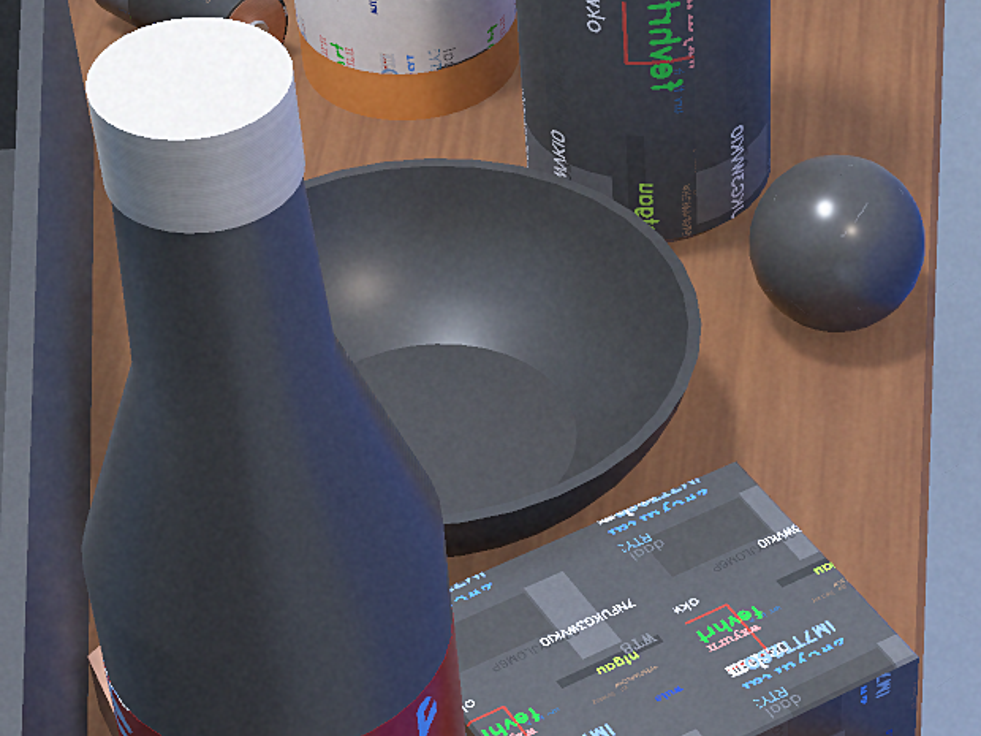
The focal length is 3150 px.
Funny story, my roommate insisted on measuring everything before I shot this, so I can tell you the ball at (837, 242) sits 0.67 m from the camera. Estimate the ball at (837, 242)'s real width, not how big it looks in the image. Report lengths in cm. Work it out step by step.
Distance from the camera = 67.0 cm (from the question)
Edges: (750, 243), (924, 243)
Apparent span = 924 - 750 = 174 px
True span = distance from the camera · apparent span / focal length = 67.0 · 174 / 3150 = 3.7 cm
